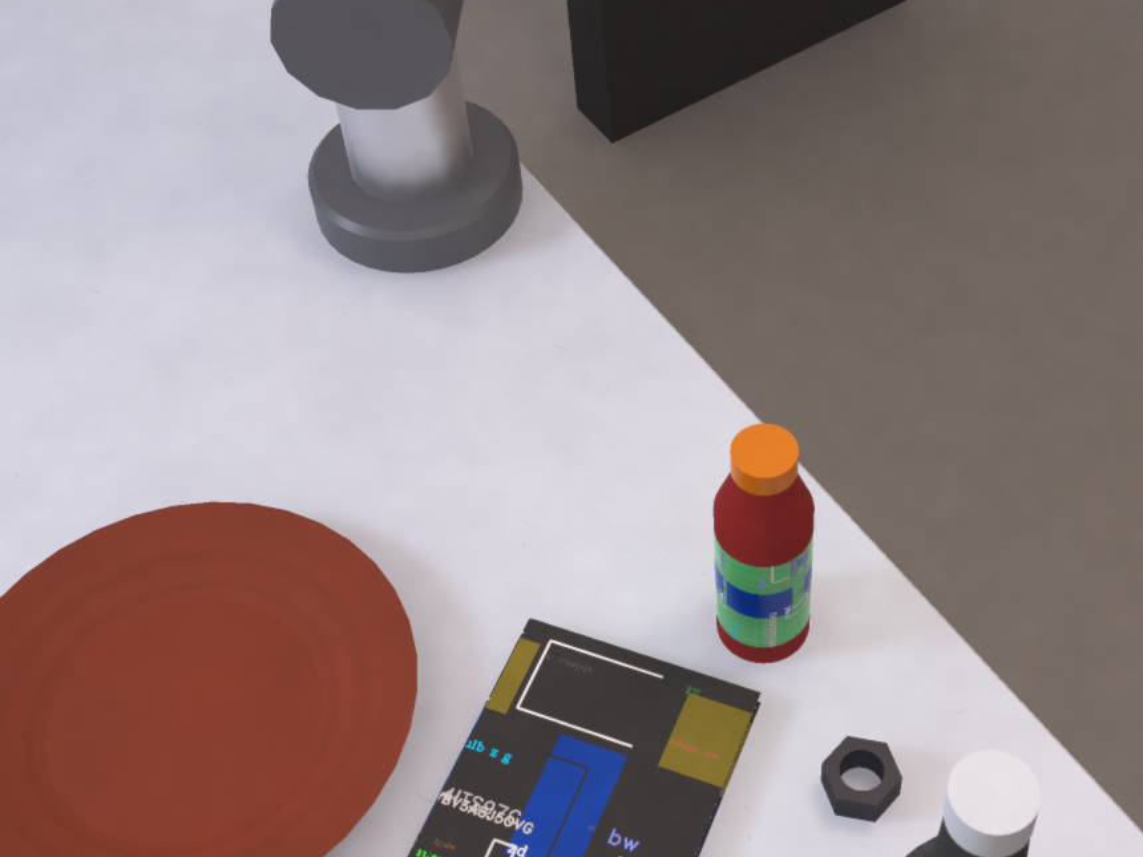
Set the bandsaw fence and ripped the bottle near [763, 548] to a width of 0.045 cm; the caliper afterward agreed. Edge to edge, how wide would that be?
About 0.045 metres, going by the photo. Is 0.045 cm a typo?
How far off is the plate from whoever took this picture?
Maybe 0.88 metres.
